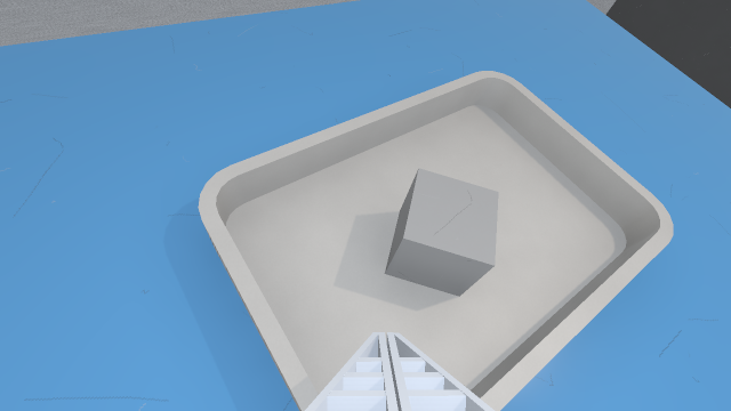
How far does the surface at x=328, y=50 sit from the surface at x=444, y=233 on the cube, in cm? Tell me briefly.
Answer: ~18.5 centimeters
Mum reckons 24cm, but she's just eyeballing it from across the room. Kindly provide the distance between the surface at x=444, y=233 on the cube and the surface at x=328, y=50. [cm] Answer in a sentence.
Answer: It comes to 18.5 centimeters.
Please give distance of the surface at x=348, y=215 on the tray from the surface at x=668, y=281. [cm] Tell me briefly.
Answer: Straight line: 18.4 centimeters.
